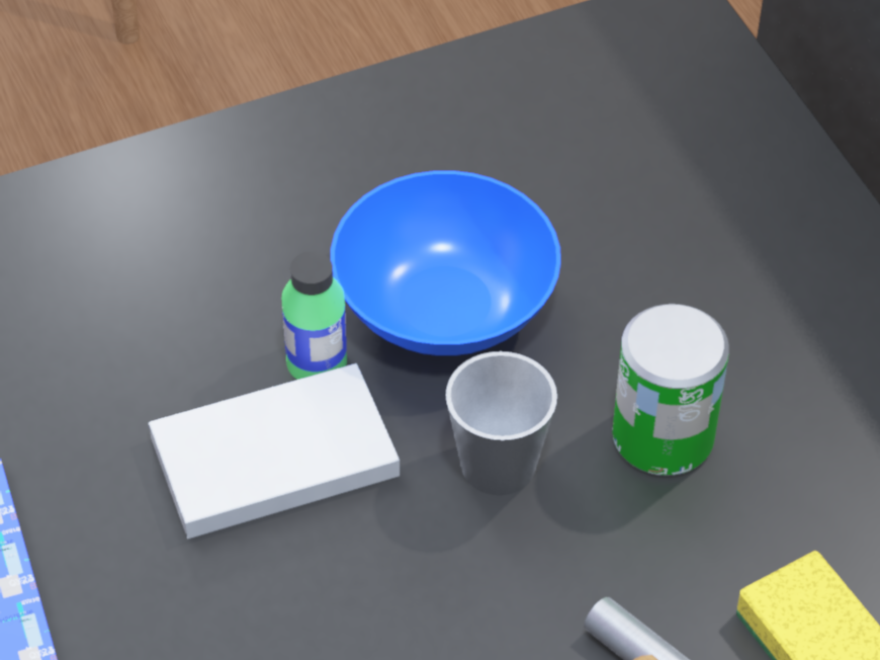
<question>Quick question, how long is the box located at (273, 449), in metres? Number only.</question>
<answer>0.16</answer>
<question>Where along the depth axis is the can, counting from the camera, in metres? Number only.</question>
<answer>1.57</answer>
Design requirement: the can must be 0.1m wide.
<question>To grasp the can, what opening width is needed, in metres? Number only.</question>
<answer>0.07</answer>
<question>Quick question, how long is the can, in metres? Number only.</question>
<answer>0.13</answer>
